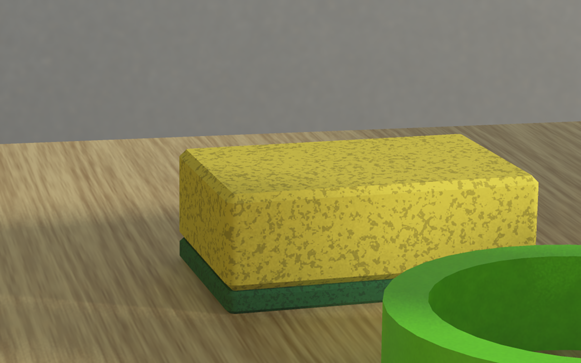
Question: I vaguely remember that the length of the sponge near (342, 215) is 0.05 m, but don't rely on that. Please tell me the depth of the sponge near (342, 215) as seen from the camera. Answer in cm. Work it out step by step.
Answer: Actual span ≈ 9.9 cm
Endpoints: (181, 233), (537, 213)
Apparent span = sqrt((537 - 181)^2 + (233 - 213)^2) = 357 px
Focal length ≈ 1920 px
Distance from the camera = focal length * actual span / apparent span = 1920 * 9.9 / 357 = 53.2 cm
